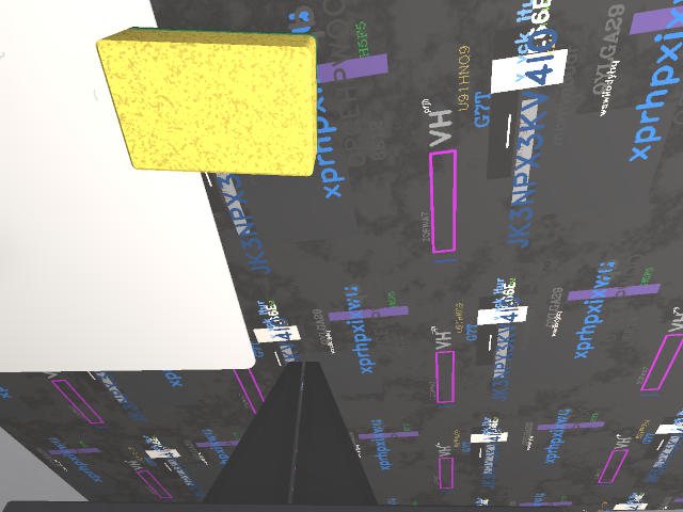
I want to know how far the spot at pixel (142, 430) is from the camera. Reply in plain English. It's about 43.9 cm away.
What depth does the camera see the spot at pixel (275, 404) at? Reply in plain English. Roughly 11.8 cm from the viewpoint.
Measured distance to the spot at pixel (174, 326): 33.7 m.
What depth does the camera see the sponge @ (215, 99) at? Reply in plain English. The depth is 19 cm.
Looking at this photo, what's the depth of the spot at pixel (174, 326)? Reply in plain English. I think there's been a mix-up: it looks like 33.7 cm, not 33.7 m.
